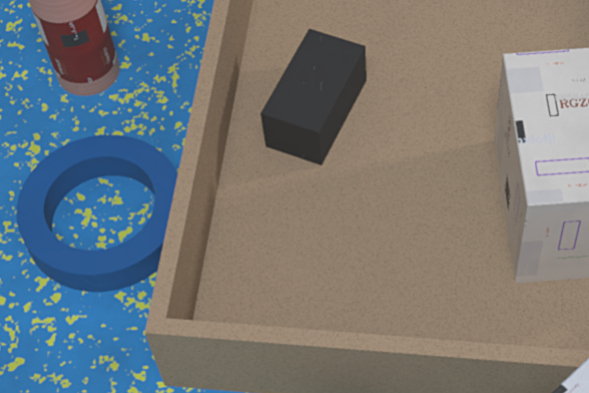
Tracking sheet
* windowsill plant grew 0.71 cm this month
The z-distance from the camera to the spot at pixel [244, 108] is 93 cm.
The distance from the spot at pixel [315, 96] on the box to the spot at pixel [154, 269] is 16 cm.
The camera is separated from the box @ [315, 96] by 88 cm.
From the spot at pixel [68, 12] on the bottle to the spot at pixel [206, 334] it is 26 cm.
